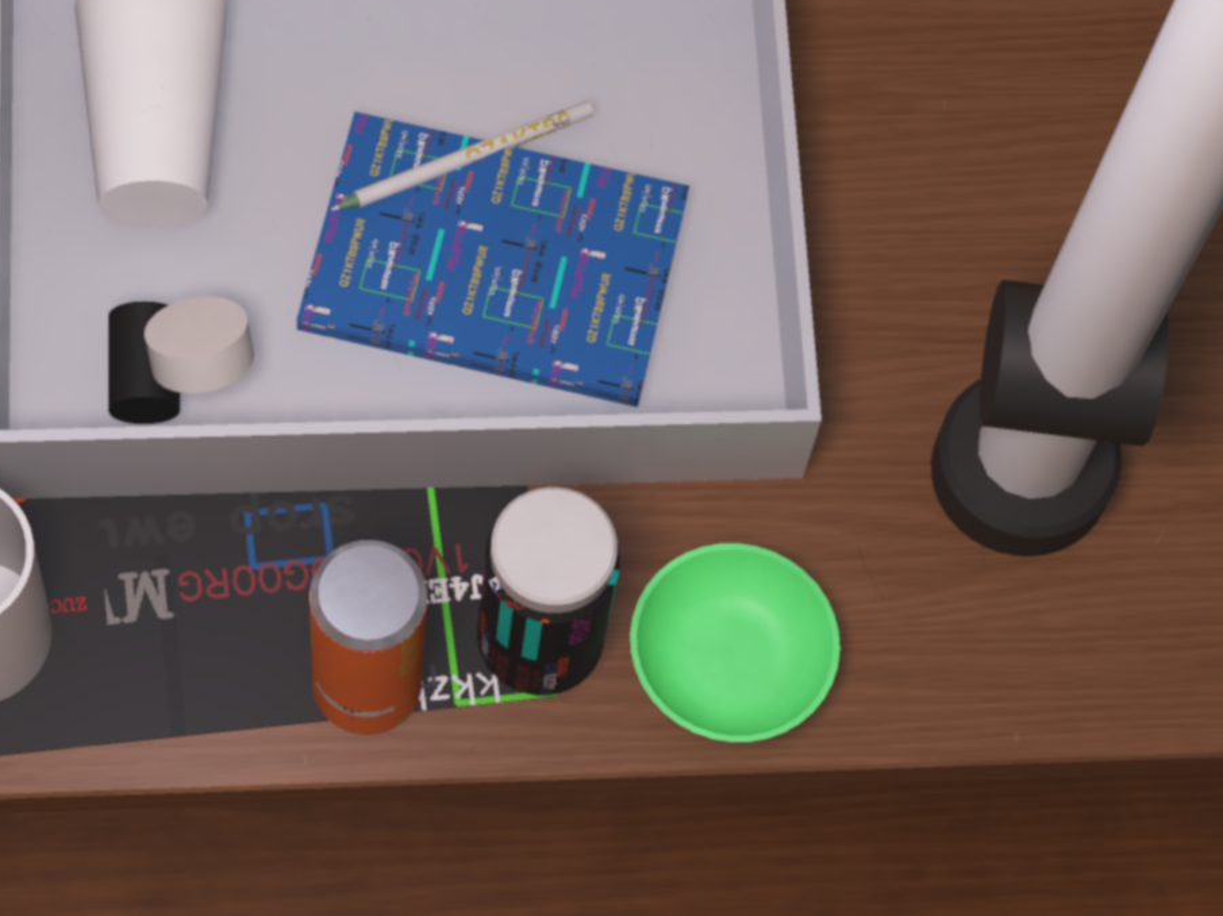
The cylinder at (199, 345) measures 0.05 m across.
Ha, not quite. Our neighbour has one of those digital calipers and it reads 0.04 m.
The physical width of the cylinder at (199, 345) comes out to 0.04 m.
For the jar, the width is 0.05 m.
